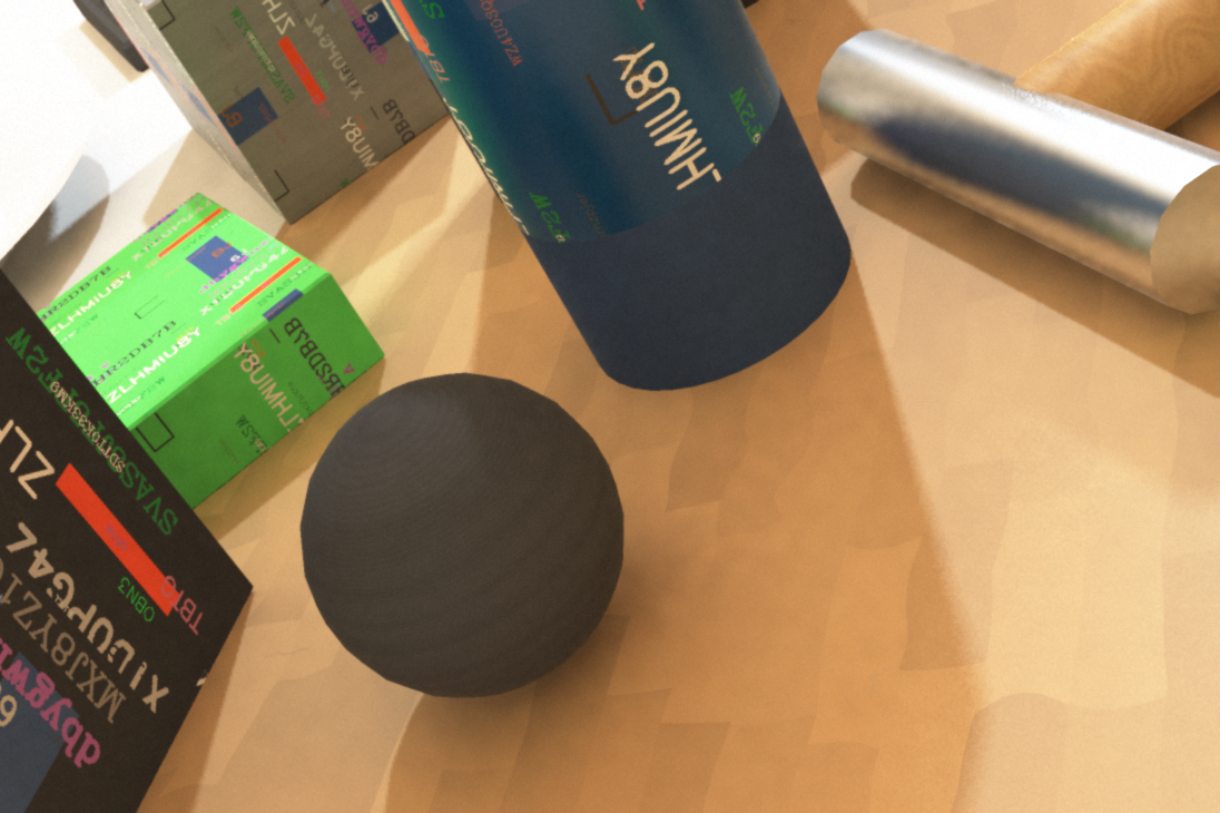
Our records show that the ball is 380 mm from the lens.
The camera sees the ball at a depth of 380 mm.
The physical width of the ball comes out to 74 mm.
